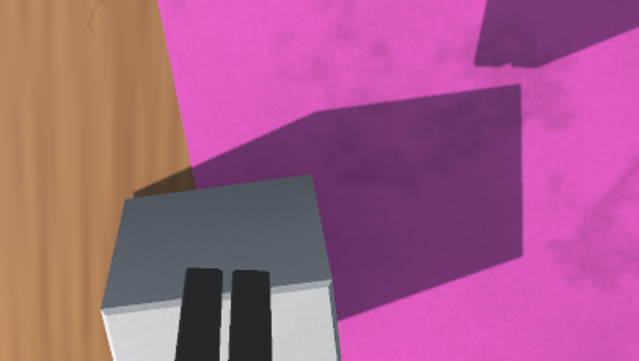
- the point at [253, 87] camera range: 12.7 cm
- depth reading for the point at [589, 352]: 15.7 cm
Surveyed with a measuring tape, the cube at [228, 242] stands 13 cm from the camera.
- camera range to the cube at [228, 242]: 13 cm
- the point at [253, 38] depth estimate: 13.5 cm
